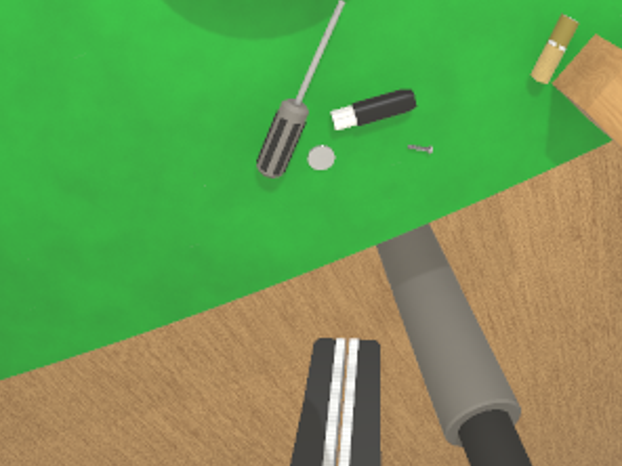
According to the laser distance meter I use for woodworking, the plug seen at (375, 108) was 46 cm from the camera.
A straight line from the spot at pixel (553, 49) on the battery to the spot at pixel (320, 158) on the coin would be 22.4 cm long.
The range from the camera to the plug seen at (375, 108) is 46 cm.
